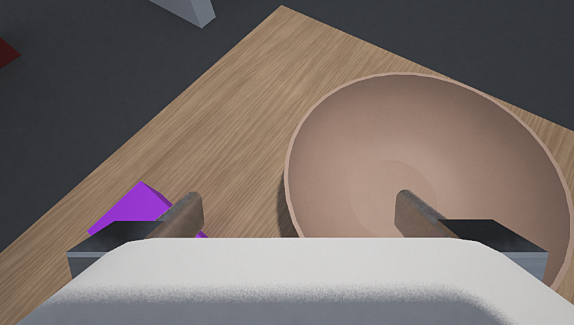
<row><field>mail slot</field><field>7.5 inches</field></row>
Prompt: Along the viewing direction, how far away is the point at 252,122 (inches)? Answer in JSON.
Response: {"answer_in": 11.3}

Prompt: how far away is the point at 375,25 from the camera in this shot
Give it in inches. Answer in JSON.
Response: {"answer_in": 56.3}

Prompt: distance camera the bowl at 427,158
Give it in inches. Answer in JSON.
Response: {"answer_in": 9.8}

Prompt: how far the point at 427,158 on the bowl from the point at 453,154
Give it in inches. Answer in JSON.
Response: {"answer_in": 0.8}

